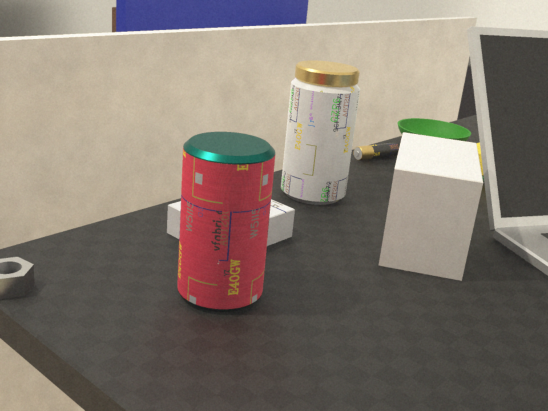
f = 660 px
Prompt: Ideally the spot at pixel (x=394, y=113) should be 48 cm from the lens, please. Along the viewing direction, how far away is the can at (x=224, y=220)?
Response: The can at (x=224, y=220) sits about 46.1 cm away.

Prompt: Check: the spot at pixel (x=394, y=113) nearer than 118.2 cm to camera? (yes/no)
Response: No.

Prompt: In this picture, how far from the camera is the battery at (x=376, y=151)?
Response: 87.6 cm from the camera.

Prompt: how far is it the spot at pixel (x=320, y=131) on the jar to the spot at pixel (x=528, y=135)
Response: Around 21.9 cm, point to point.

